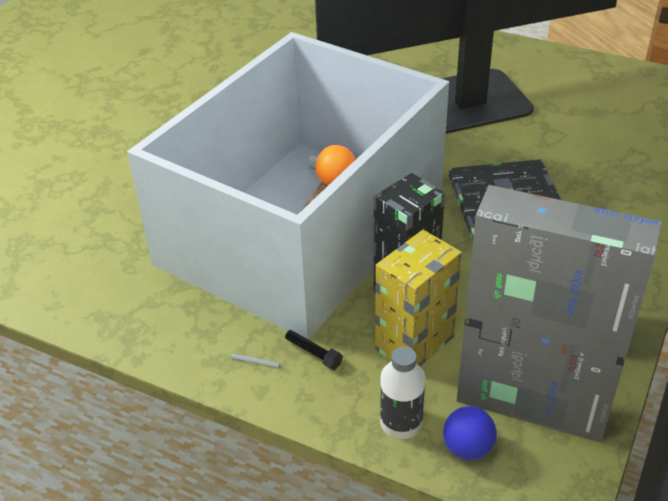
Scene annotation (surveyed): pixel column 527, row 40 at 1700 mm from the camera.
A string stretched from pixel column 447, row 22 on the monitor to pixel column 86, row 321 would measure 720 mm.
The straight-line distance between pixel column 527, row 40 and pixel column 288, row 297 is 847 mm.
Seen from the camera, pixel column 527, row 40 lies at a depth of 1700 mm.
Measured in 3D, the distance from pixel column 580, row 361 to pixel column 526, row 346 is 58 mm.
